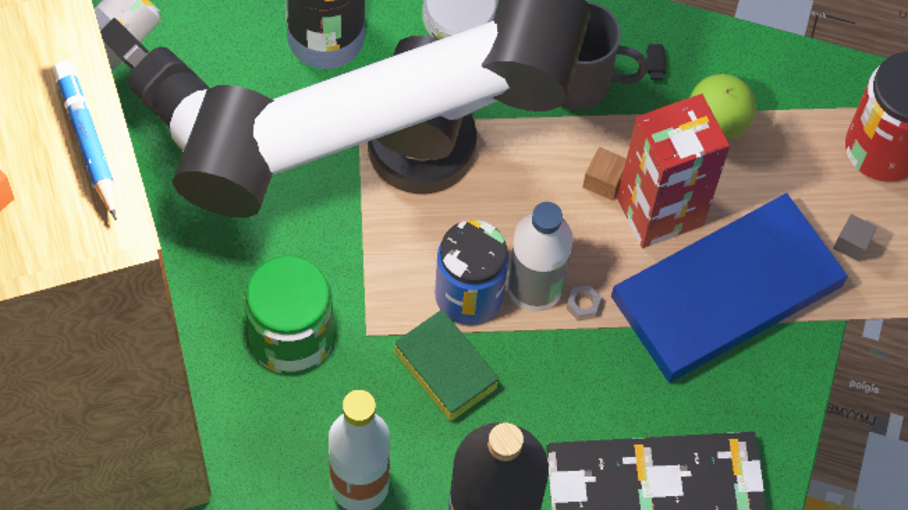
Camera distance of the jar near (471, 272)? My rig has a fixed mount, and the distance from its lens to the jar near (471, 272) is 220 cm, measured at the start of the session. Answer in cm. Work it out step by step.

Depth ≈ 220.0 cm (your figure)
Answer: 220.0 cm
